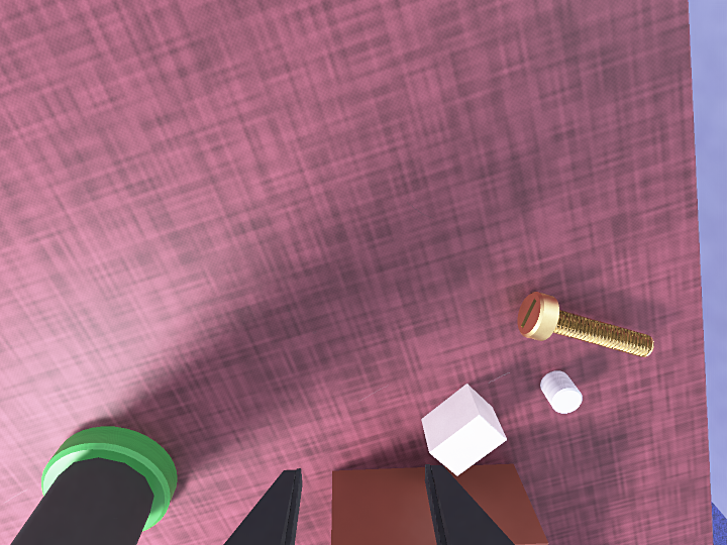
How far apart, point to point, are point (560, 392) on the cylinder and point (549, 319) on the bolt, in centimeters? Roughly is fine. 6
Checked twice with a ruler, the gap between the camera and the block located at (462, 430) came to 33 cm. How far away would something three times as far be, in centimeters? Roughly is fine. 99
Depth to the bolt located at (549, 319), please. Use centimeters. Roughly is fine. 31
